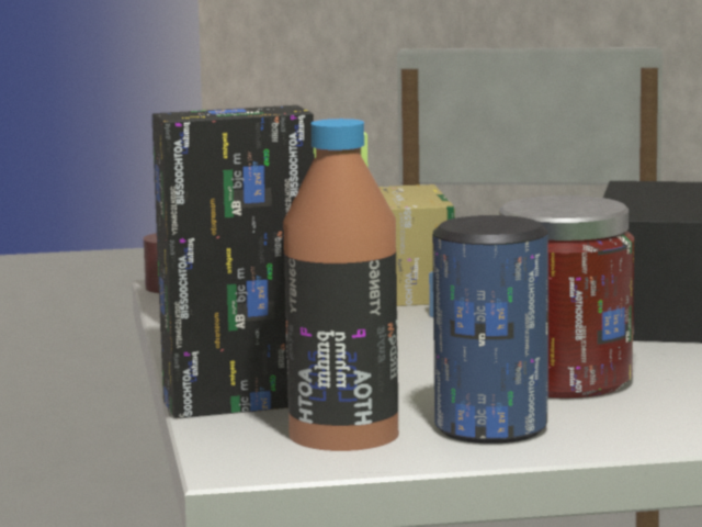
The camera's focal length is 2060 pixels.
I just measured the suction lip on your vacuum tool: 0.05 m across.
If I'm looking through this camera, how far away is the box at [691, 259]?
about 1.379 m
